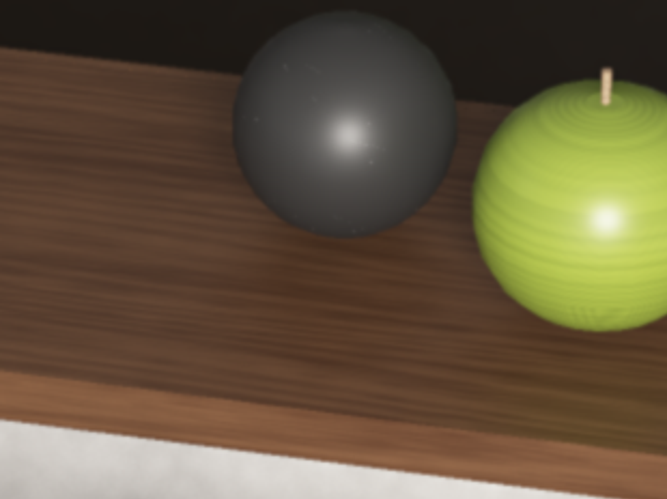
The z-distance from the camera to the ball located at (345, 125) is 1.43 metres.
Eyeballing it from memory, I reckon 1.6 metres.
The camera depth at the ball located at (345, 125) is 1.43 metres.
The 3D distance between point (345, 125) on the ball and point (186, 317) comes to 0.07 metres.
